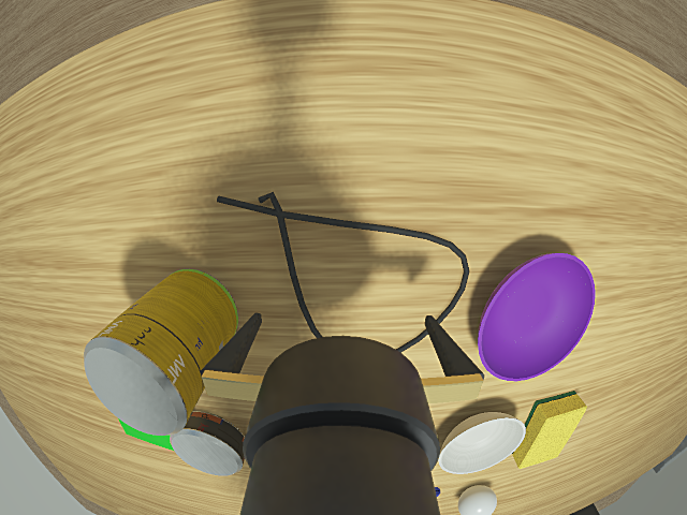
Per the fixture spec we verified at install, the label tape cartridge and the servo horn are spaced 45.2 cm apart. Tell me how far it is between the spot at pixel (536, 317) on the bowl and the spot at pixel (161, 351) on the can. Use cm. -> 28.2 cm.
